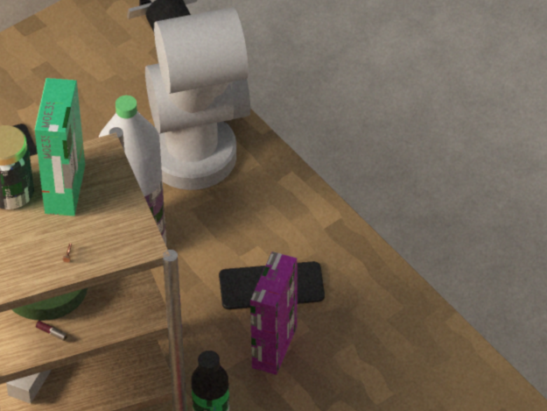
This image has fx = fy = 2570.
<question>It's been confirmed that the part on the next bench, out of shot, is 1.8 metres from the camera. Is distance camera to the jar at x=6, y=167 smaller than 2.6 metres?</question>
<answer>Nope</answer>
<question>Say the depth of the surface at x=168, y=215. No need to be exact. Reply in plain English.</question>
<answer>Measured from the camera, the surface at x=168, y=215 is 3.9 metres away.</answer>
